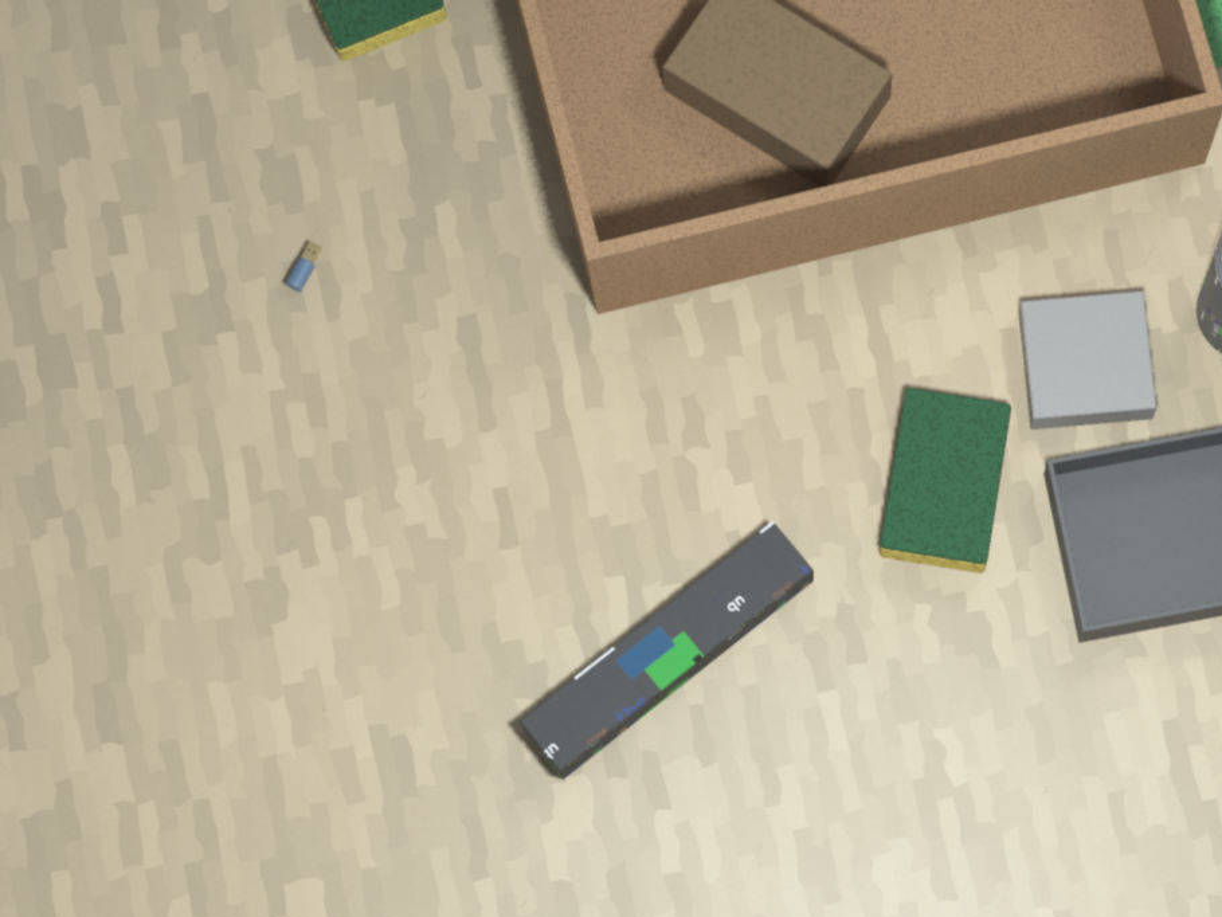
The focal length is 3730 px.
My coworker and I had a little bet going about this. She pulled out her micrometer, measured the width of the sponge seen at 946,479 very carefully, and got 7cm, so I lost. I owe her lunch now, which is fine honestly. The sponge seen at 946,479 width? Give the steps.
Real size ≈ 7.0 cm (from the question)
No estimate is needed, so the answer is 7.0 cm.
